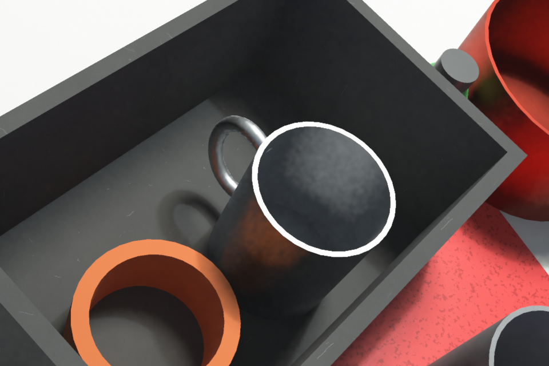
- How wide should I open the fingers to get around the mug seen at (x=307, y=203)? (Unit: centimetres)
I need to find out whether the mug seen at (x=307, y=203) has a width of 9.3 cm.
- 11.1 cm.
